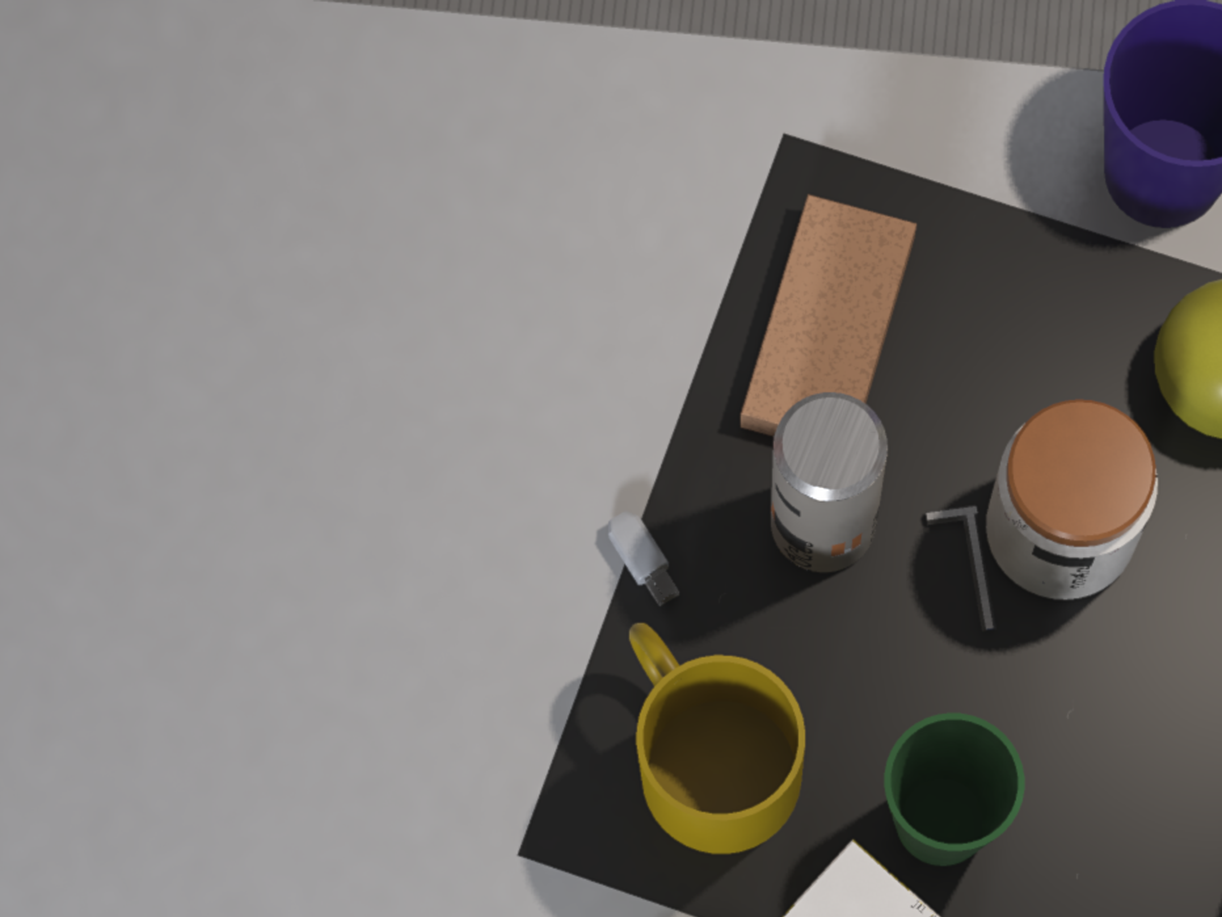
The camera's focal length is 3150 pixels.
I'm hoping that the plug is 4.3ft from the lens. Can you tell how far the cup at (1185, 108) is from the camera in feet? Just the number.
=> 5.3
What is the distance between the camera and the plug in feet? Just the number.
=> 5.2
